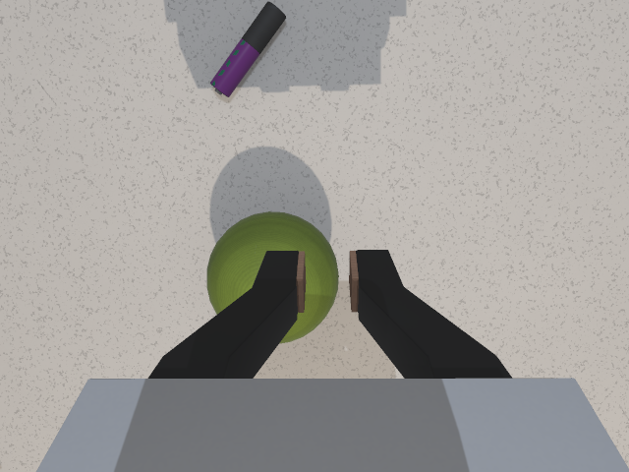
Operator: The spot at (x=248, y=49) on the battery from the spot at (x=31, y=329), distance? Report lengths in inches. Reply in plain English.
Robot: Estimated: 7 inches.
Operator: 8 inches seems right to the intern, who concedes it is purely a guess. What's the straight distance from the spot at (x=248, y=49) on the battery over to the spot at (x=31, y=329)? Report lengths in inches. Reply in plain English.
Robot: Close to 7 inches.
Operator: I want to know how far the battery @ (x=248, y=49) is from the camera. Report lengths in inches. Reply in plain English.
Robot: It's 8 inches away.
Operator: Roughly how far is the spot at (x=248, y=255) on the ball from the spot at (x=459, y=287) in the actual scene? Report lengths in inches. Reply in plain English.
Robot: It comes to 5 inches.
